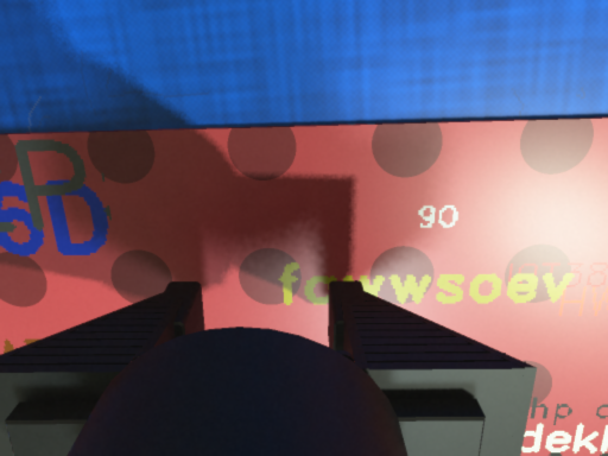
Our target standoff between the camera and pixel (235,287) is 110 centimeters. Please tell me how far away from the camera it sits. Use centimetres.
I'd estimate 15.7 centimeters.
